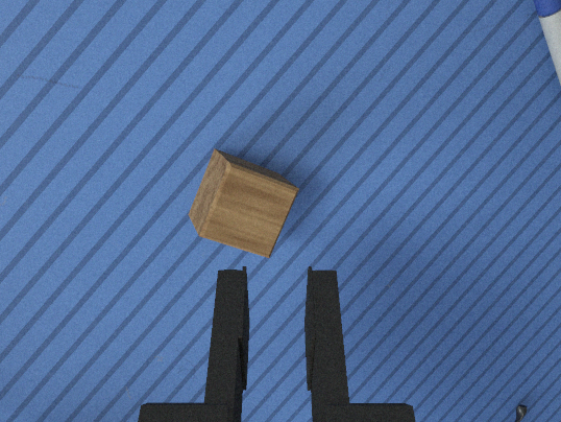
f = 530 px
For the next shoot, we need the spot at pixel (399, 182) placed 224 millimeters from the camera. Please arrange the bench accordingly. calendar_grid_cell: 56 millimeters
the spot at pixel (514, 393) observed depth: 256 millimeters
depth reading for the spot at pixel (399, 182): 202 millimeters
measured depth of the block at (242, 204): 160 millimeters
